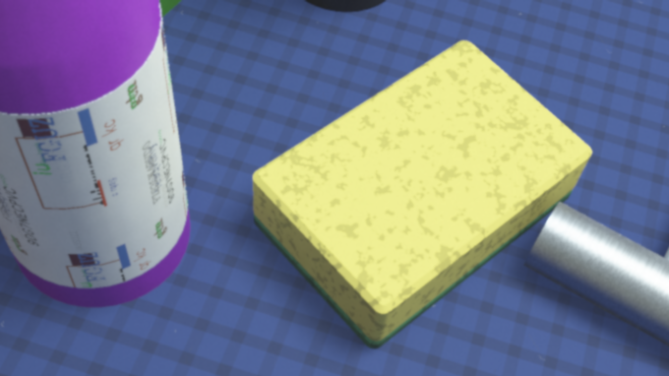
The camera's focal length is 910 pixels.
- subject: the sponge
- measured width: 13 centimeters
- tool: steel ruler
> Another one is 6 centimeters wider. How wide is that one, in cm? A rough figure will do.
19 centimeters.
